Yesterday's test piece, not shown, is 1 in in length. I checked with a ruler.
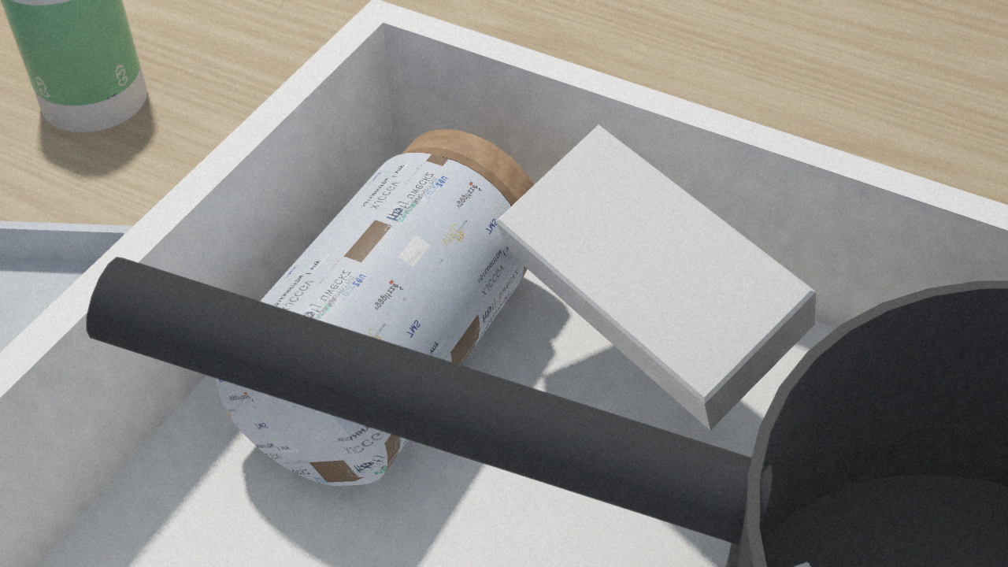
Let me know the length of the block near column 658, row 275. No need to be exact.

4 in, roughly.

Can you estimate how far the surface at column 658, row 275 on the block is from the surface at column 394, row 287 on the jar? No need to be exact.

Around 3 in, point to point.

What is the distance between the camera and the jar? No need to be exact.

15 in or so.

